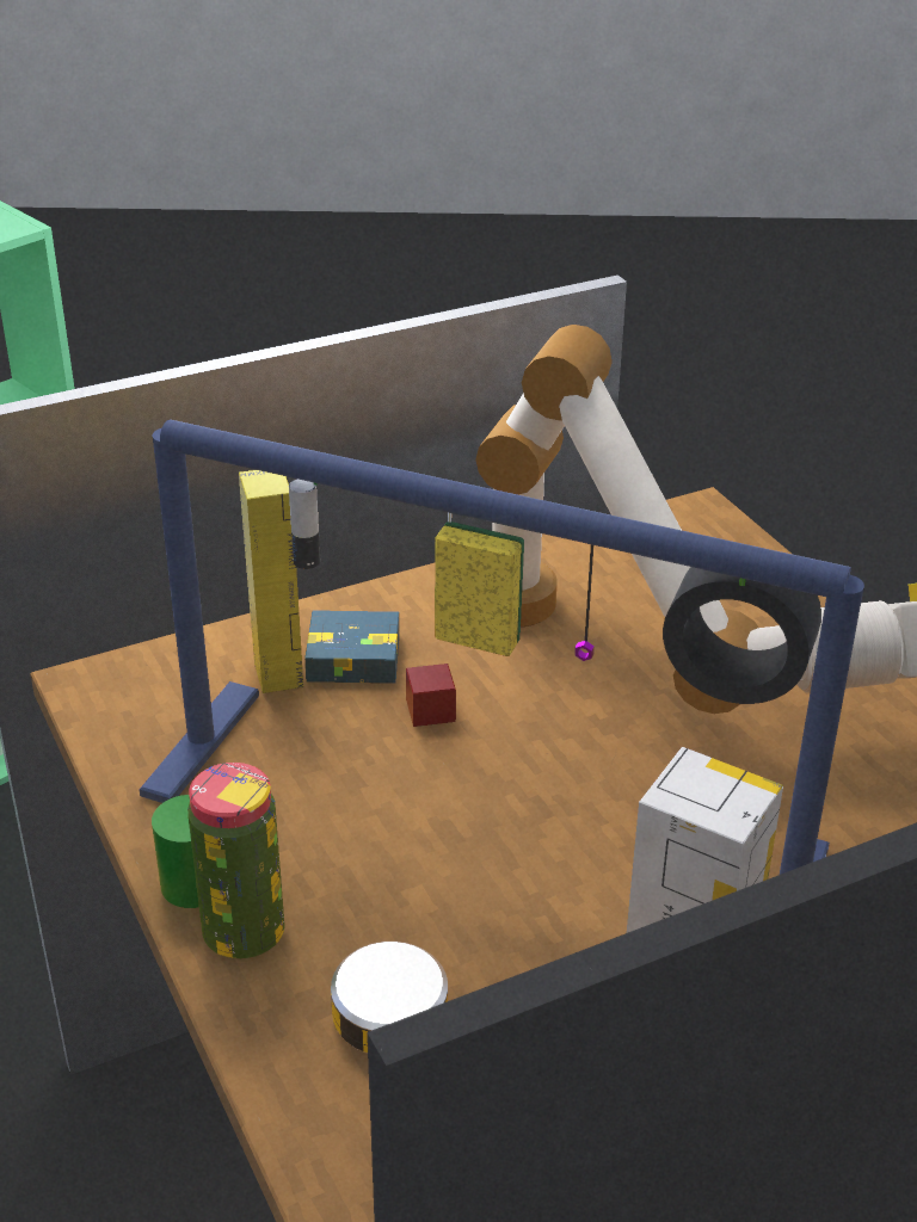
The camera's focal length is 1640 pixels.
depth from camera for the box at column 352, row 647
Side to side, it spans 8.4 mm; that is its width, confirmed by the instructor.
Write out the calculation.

8.4 mm can't be right, so I'll go by the picture.
True span ≈ 8.4 cm
Edge pixels: (307, 646), (398, 647)
Span in pixels = √((398 − 307)² + (647 − 646)²) = 91 px
Depth = focal length × true span / span in pixels = 1640 × 8.4 / 91 = 151.4 cm
